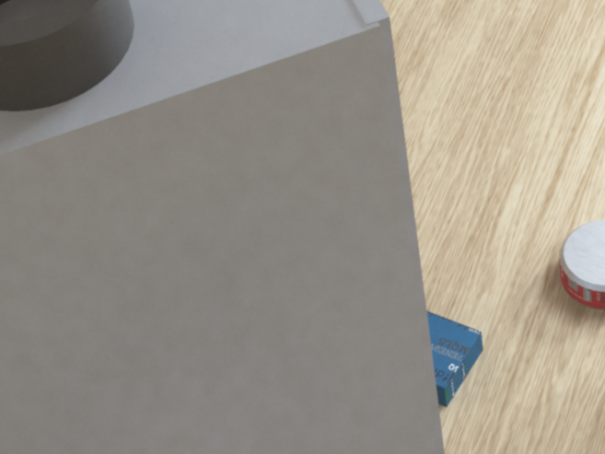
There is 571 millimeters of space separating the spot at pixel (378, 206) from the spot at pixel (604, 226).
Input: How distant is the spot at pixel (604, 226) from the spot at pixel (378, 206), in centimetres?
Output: 57.1
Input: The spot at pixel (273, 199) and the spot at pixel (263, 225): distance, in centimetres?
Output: 1.7
